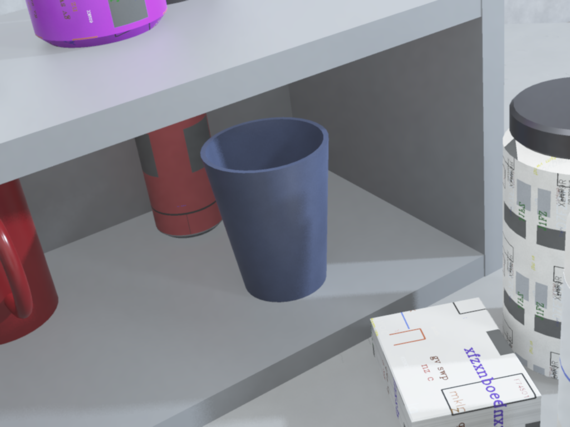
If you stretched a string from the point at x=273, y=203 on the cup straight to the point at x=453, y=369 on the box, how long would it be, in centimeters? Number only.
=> 13
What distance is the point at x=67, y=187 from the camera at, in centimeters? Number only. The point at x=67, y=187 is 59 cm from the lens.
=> 59
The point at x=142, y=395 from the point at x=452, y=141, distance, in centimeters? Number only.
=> 24
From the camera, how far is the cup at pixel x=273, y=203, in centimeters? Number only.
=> 46
